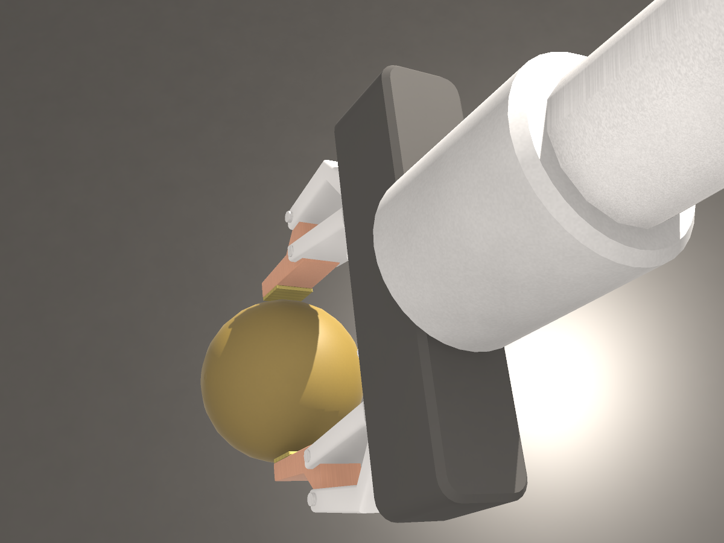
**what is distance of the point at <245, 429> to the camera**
Approximately 12.9 inches.

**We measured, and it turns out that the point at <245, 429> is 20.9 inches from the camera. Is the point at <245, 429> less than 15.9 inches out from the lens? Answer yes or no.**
No.

